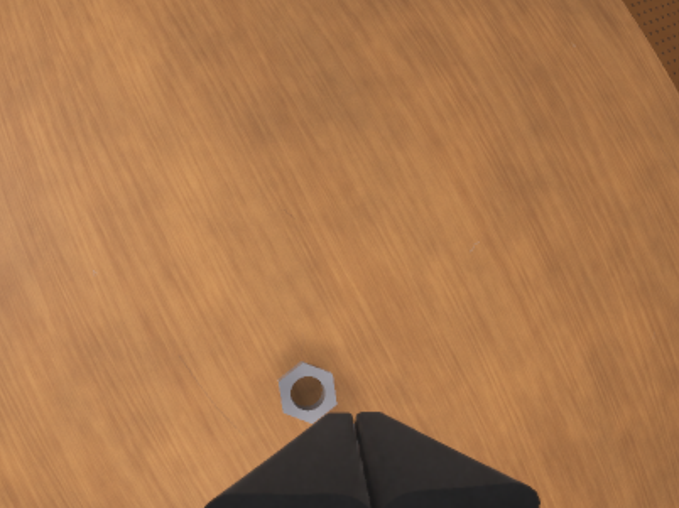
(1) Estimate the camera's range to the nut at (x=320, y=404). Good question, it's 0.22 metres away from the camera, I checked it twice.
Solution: 0.22 metres
